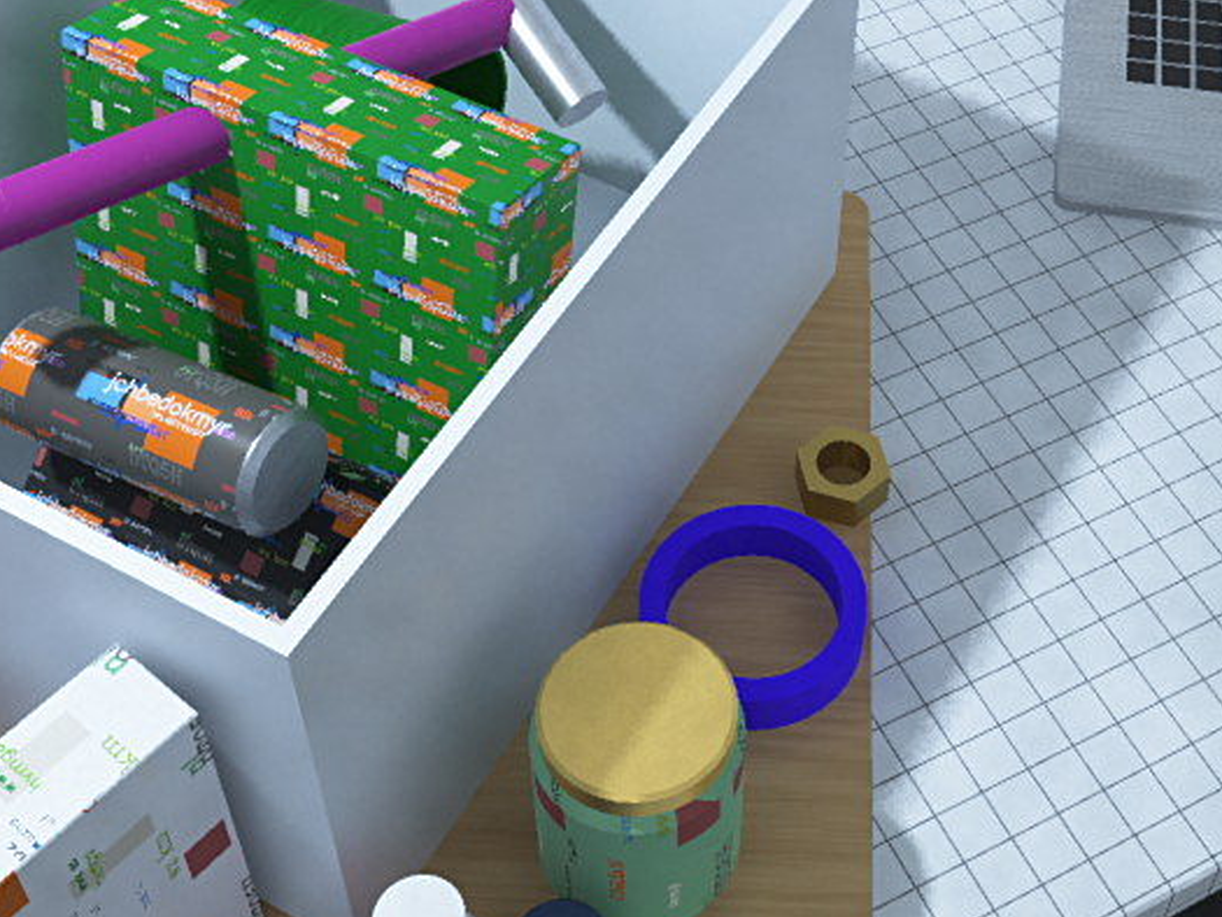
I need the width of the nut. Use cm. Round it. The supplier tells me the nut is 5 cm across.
5 cm
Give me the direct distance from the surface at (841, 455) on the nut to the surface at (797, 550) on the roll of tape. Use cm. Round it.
around 7 cm
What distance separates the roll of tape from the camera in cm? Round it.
around 112 cm
